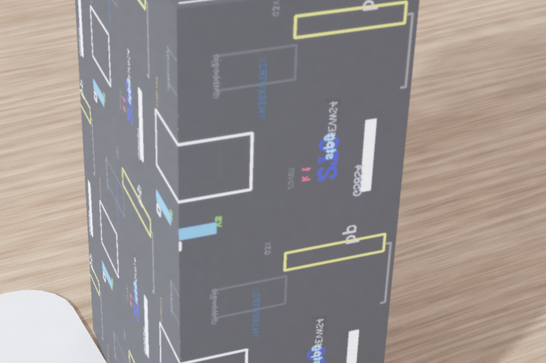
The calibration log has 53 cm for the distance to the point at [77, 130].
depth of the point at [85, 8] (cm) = 34.1
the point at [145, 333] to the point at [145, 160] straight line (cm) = 5.6
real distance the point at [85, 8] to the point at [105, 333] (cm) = 10.7
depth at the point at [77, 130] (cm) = 53
